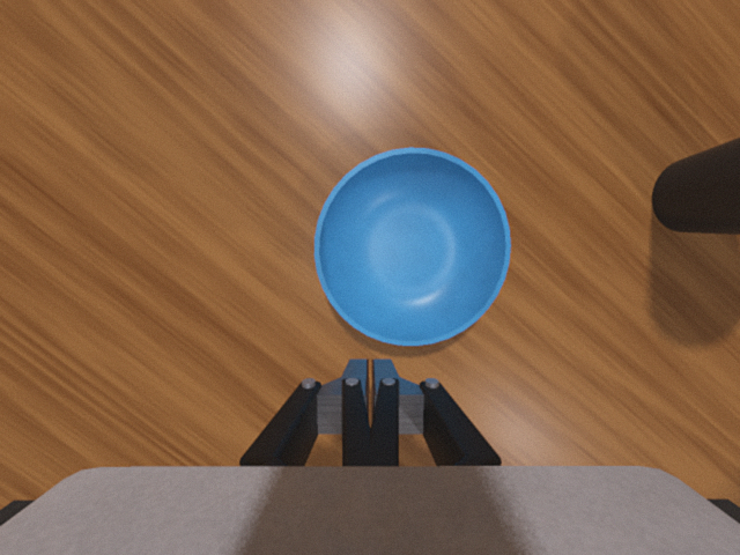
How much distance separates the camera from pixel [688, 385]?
21.1 cm
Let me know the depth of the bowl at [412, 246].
19.2 cm
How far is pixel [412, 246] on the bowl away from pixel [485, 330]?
8 cm
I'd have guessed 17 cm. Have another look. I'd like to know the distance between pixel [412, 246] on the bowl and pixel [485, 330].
8 cm
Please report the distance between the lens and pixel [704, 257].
20.1 cm
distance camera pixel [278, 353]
20.1 cm
